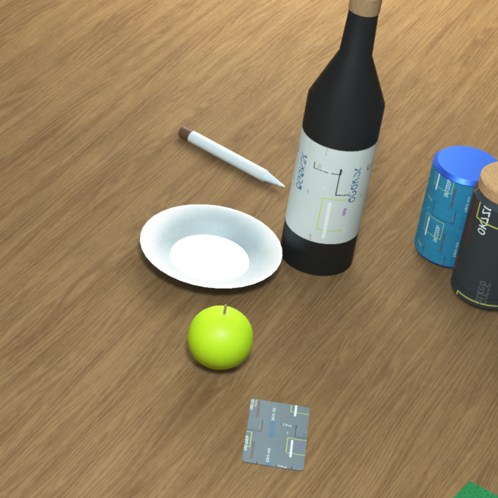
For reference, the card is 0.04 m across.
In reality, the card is 0.04 m wide.
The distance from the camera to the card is 1.13 m.
